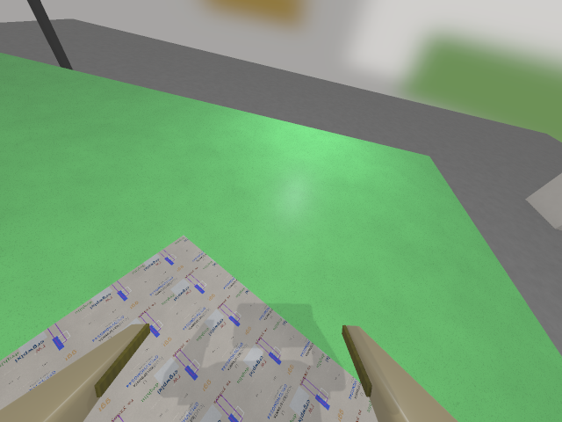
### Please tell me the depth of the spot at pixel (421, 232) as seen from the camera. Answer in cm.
36.2 cm.

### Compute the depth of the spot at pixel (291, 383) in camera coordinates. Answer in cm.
19.1 cm.

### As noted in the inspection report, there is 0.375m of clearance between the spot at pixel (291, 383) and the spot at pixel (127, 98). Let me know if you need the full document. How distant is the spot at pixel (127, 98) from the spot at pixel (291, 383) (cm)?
37.5 cm.

